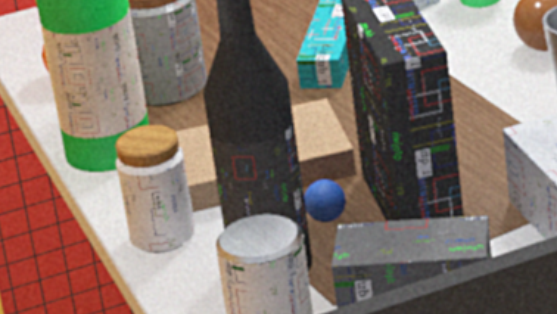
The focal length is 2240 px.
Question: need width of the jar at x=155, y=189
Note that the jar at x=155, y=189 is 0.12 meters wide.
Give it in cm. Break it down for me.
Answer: Real span = 12.0 cm (from the question)
No estimate is needed, so the answer is 12.0 cm.
